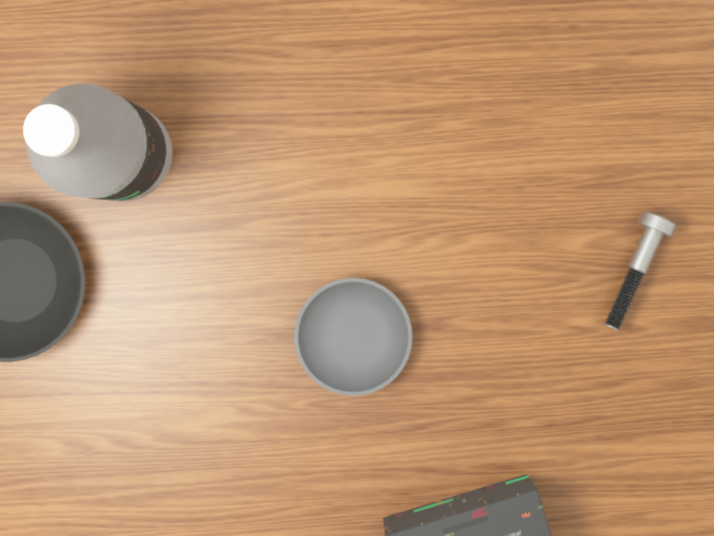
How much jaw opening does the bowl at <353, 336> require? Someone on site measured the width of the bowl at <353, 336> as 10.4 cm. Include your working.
Physical size = 10.4 cm (your figure)
No estimate is needed, so the answer is 10.4 cm.
